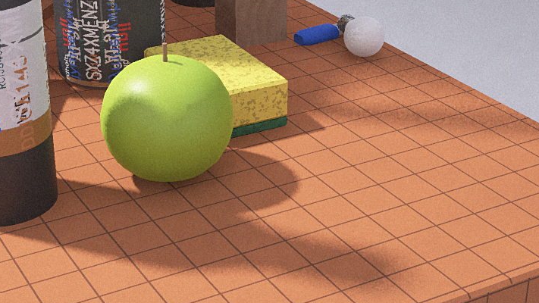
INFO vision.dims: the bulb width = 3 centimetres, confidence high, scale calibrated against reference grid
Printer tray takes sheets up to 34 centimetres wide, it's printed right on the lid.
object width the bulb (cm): 3
